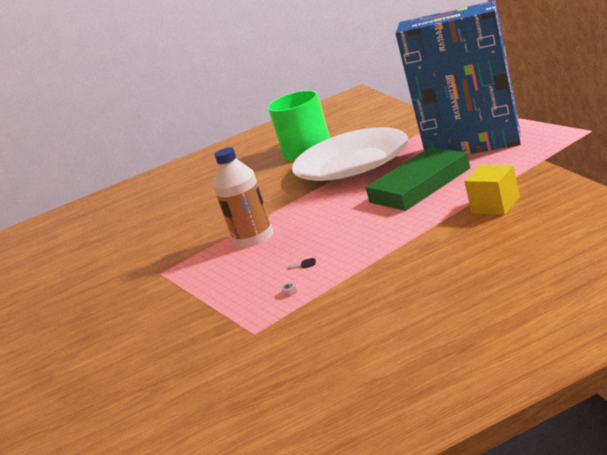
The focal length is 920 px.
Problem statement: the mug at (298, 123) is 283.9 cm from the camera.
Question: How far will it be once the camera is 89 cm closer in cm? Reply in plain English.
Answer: That comes to 194.9 cm.

